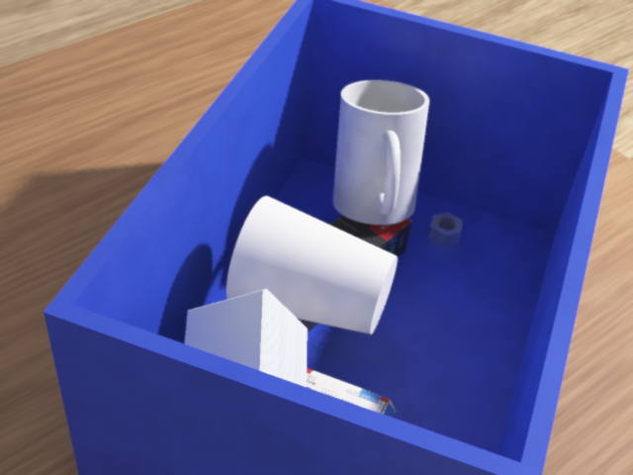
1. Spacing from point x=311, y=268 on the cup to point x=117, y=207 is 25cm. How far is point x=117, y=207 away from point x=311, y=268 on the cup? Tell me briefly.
Straight line: 25cm.
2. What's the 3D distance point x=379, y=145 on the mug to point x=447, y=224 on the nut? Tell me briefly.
It comes to 13.5cm.
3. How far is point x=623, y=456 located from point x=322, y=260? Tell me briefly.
Straight line: 25.4cm.
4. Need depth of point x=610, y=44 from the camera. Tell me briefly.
Depth: 220.7cm.
